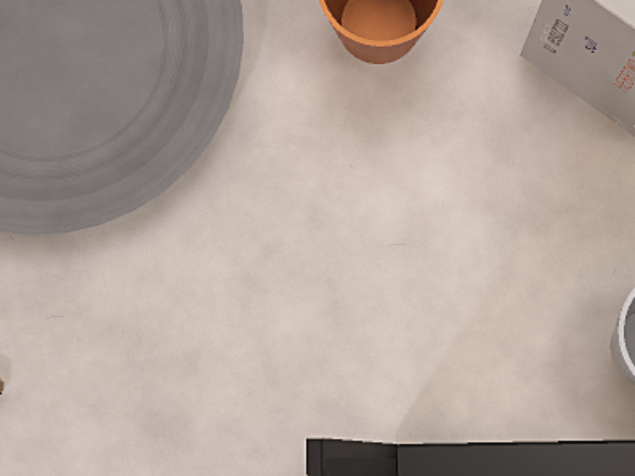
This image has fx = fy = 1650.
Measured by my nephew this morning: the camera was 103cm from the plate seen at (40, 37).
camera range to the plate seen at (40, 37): 103cm
